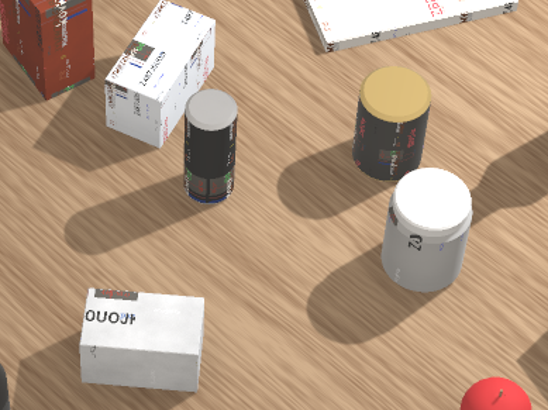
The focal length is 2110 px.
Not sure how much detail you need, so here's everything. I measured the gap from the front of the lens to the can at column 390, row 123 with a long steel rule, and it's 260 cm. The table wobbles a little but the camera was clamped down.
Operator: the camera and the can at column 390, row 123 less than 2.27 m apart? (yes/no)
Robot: no
